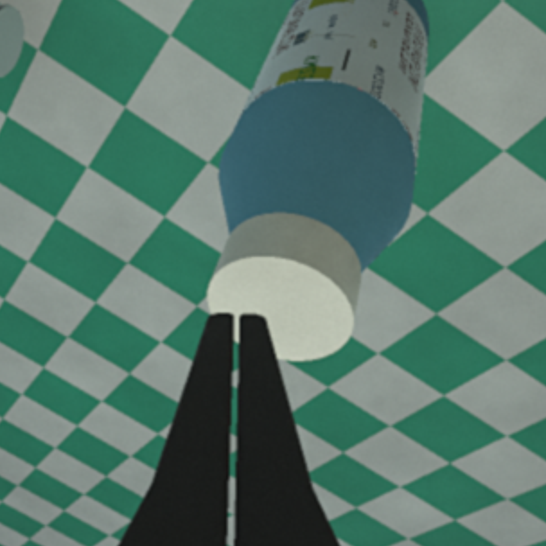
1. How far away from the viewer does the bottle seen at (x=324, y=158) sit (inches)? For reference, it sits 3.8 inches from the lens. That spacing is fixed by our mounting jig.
3.8 inches
